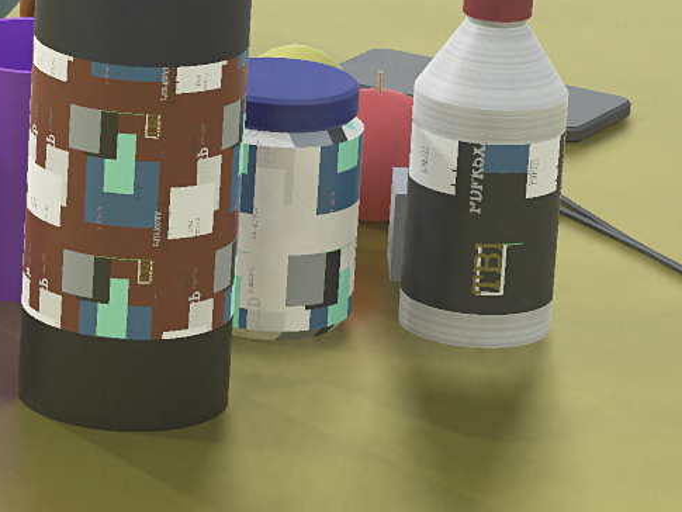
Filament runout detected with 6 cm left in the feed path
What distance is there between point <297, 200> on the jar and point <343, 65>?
About 42 cm, straight-line.
